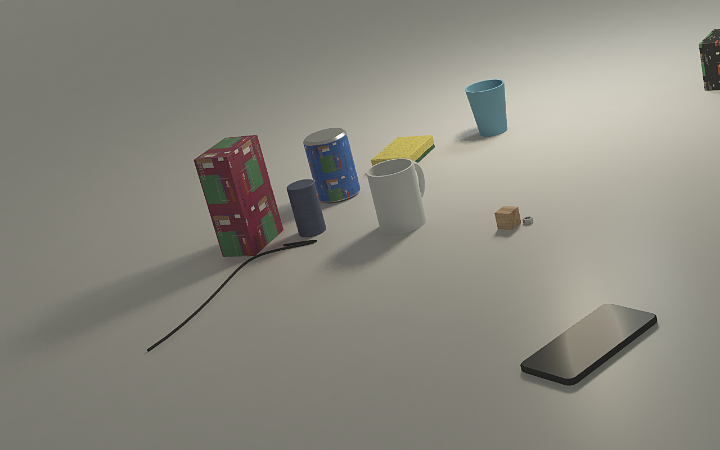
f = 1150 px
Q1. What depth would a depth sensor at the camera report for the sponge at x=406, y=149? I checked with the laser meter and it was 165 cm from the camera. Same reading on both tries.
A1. The depth is 165 cm.

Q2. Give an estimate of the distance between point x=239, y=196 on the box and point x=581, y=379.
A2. Straight line: 58 cm.

